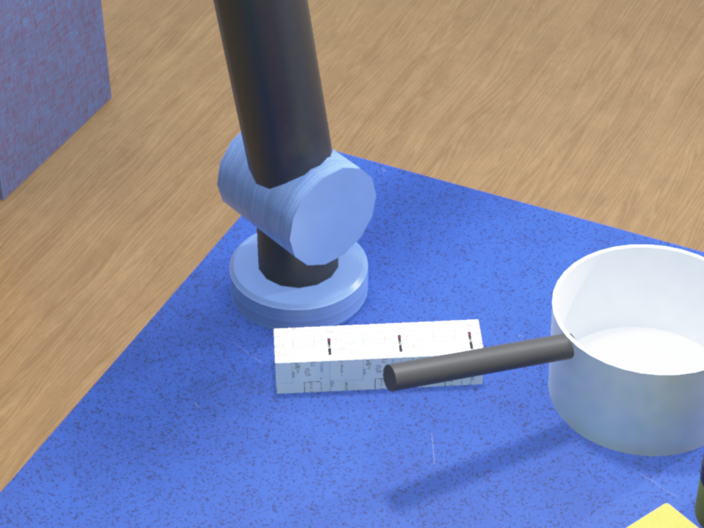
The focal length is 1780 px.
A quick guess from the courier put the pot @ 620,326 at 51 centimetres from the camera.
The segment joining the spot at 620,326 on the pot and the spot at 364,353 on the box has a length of 25 centimetres.
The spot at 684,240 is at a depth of 282 centimetres.
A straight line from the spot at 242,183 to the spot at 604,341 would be 36 centimetres long.
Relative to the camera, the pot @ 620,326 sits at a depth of 162 centimetres.
